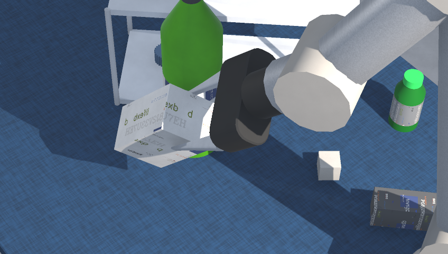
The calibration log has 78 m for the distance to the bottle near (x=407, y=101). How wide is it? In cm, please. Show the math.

78 m can't be right, so I'll go by the picture.
Distance from the camera ≈ 147.8 cm
Opposite edges: (393, 97), (422, 104)
Span in the image = sqrt((422 - 393)^2 + (104 - 97)^2) = 30 px
Focal length ≈ 950 px
Physical span = distance from the camera * span in the image / focal length = 147.8 * 30 / 950 = 4.7 cm
